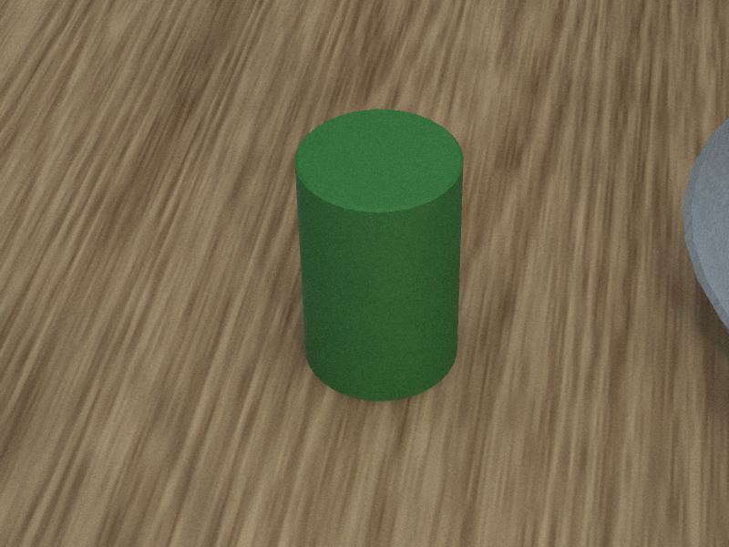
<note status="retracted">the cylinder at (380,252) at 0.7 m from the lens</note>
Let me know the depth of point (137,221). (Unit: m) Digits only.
0.643
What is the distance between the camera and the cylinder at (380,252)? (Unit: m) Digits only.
0.518
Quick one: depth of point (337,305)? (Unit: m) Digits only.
0.539
